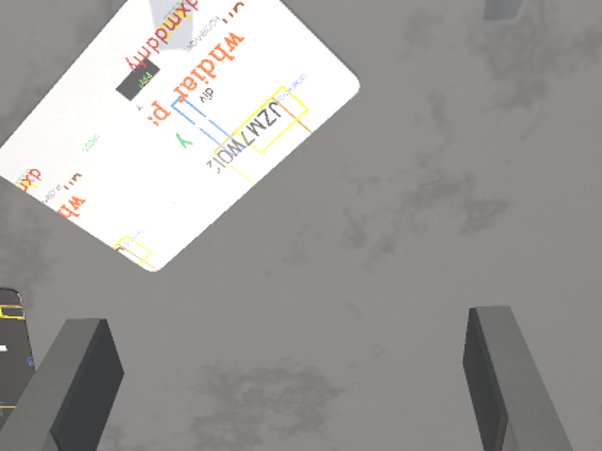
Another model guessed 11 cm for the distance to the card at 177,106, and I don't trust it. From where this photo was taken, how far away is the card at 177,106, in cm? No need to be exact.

The camera sees the card at 177,106 at a depth of 15 cm.

